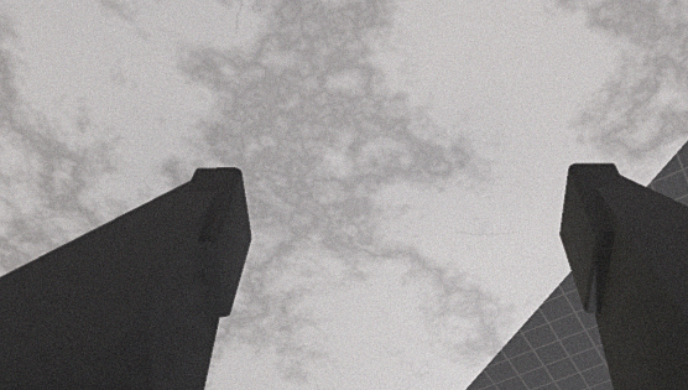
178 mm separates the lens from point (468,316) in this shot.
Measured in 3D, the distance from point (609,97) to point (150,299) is 107 mm.
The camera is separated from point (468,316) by 178 mm.
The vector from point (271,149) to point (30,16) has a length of 52 mm.
